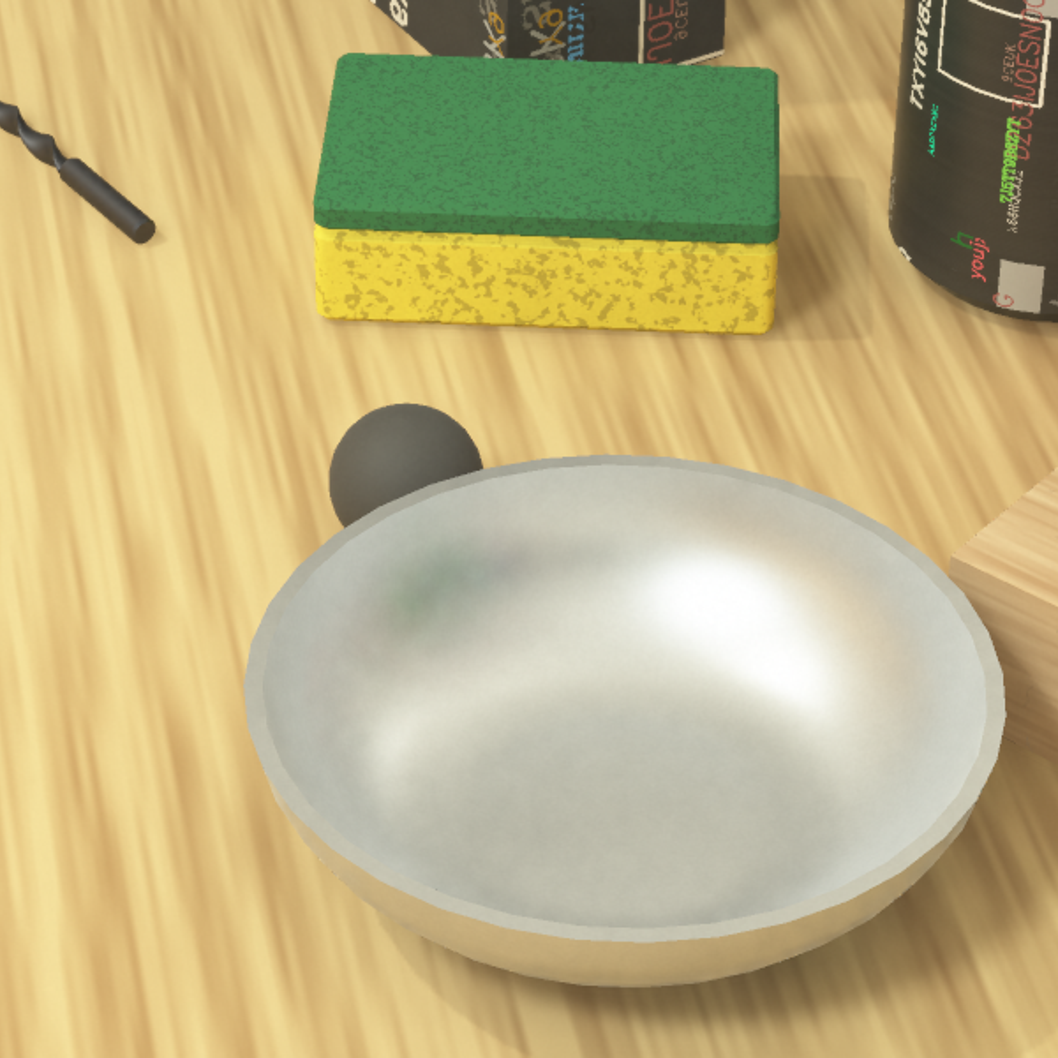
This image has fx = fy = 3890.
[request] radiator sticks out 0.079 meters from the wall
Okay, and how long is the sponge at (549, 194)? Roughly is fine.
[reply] about 0.09 meters
